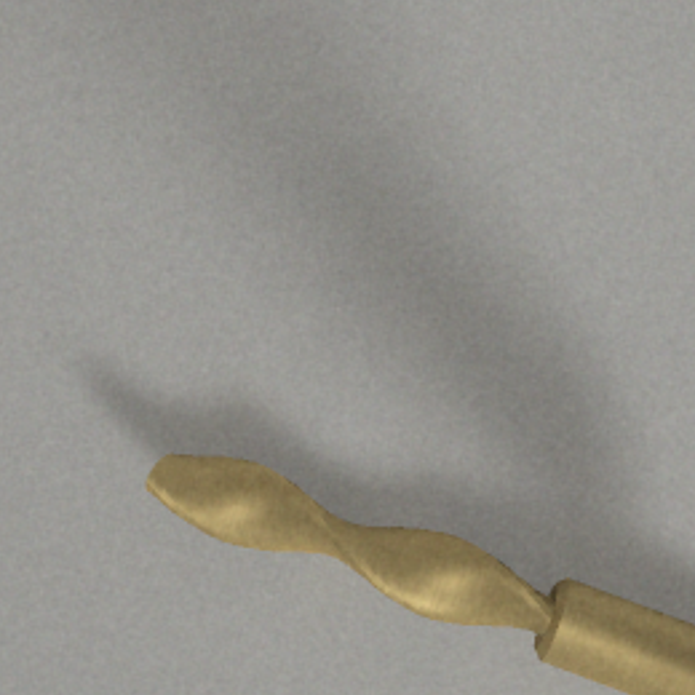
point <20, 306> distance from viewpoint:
16.8 cm
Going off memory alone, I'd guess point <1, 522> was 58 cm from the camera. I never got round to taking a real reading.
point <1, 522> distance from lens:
17.2 cm
